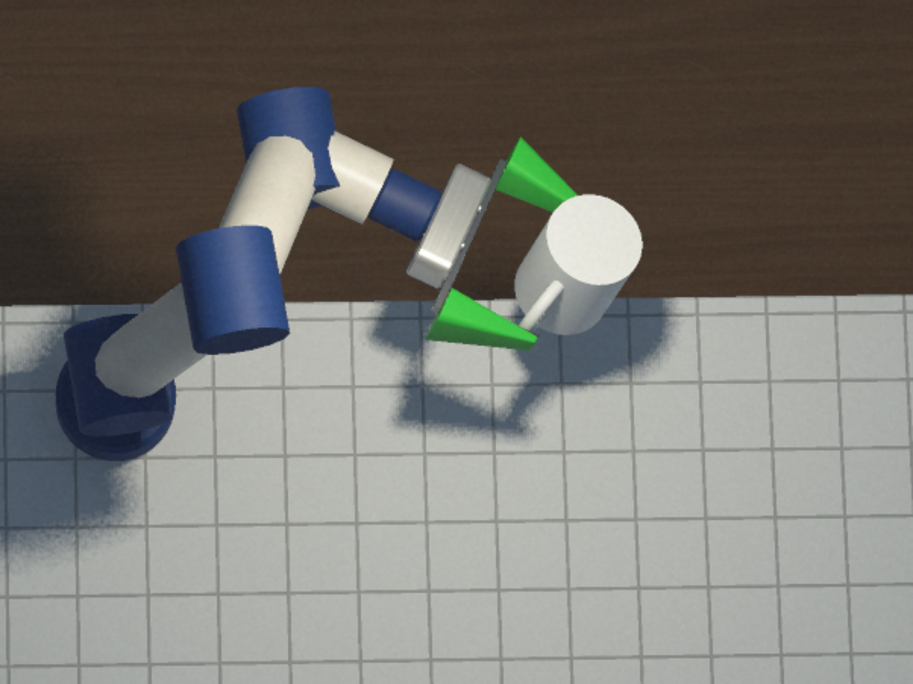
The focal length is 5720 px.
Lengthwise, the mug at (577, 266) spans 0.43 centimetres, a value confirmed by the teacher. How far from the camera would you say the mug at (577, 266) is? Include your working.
0.43 centimetres can't be right, so I'll go by the picture.
Physical size: about 11.2 cm
Opposite edges: (539, 327), (616, 204)
Size in the image = sqrt((616 - 539)^2 + (327 - 204)^2) = 145 px
Distance from the camera = focal length * physical size / size in the image = 5720 * 11.2 / 145 = 441.8 cm
